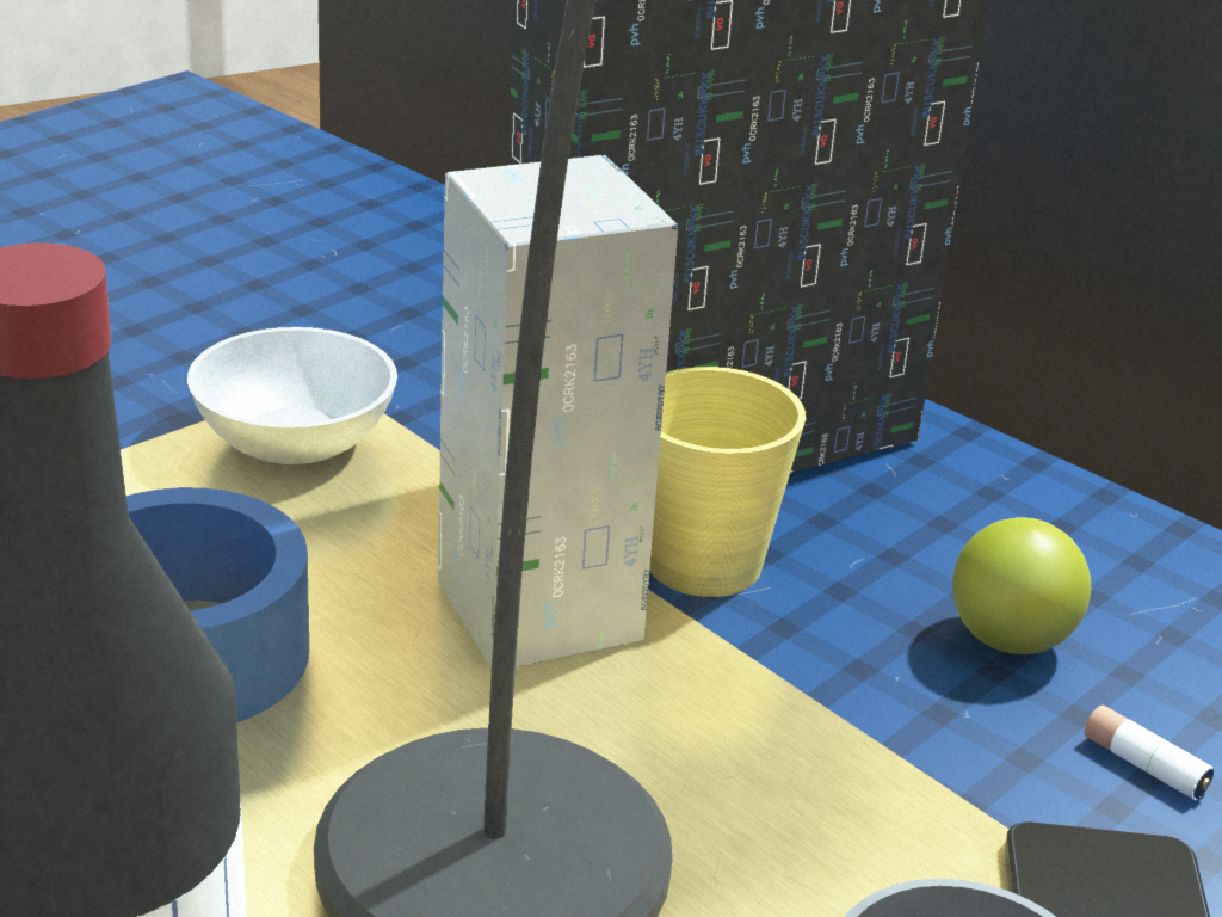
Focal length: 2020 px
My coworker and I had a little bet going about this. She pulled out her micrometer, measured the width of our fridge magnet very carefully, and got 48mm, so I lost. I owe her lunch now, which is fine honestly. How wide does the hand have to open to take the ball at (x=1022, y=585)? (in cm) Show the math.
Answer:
Distance ≈ 82.6 cm
Edges: (952, 585), (1090, 585)
Apparent size = 1090 − 952 = 138 px
True size = distance × apparent size / focal length = 82.6 × 138 / 2020 = 5.6 cm
